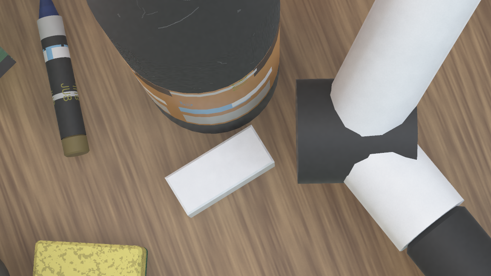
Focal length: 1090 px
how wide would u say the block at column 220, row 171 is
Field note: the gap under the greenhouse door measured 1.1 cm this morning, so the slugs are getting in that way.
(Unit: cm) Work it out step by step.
Distance from the camera ≈ 67.4 cm
Endpoints: (208, 151), (233, 192)
Span in the image = √((233 − 208)² + (192 − 151)²) = 48 px
True span = distance from the camera × span in the image / focal length = 67.4 × 48 / 1090 = 3.0 cm
